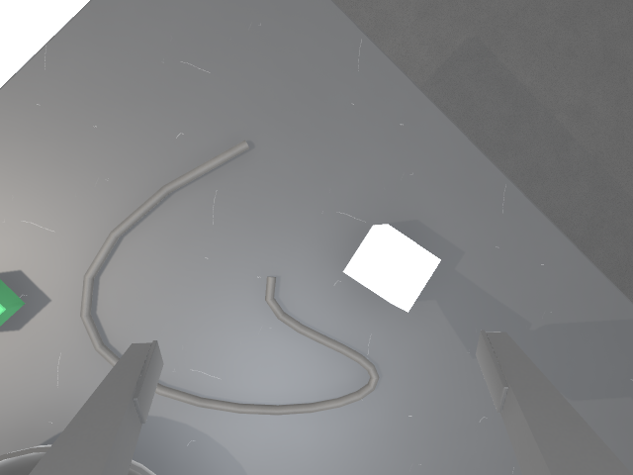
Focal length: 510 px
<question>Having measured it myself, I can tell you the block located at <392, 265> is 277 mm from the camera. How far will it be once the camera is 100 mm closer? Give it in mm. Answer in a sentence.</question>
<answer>It works out to 177 mm.</answer>
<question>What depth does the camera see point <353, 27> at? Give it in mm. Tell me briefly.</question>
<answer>308 mm from the camera.</answer>
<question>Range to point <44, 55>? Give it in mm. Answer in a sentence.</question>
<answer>The depth is 287 mm.</answer>
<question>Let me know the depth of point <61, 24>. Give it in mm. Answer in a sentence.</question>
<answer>The depth is 757 mm.</answer>
